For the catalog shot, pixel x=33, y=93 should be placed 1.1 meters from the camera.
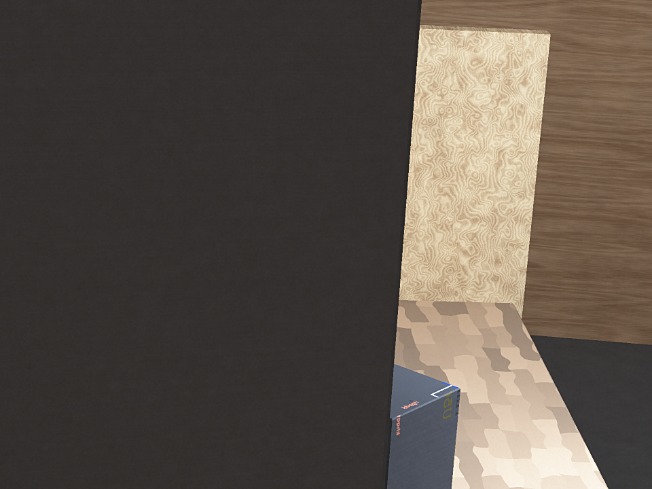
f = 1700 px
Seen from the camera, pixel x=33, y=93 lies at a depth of 0.806 meters.
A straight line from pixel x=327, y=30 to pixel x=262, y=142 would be 0.064 meters long.
